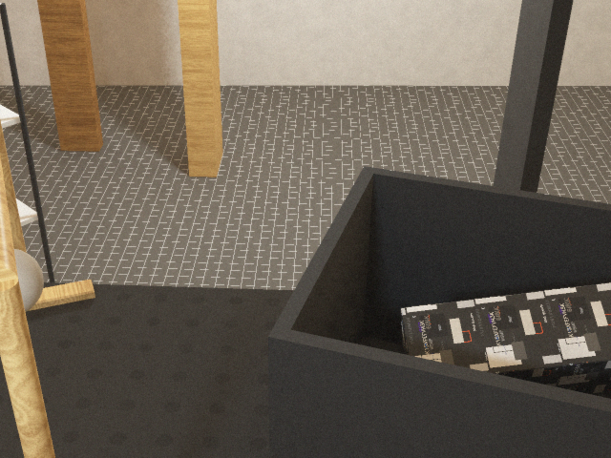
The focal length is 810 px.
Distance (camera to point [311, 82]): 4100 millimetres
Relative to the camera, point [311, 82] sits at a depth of 4100 millimetres.
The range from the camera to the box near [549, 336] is 675 millimetres.
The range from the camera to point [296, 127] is 3673 millimetres.
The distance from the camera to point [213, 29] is 3021 millimetres.
